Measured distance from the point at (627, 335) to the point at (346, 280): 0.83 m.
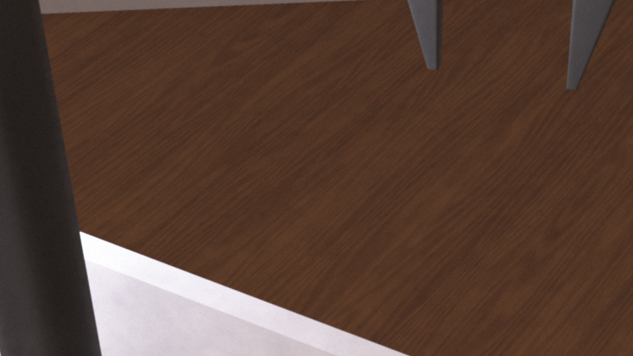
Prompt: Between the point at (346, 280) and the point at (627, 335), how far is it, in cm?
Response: 83 cm

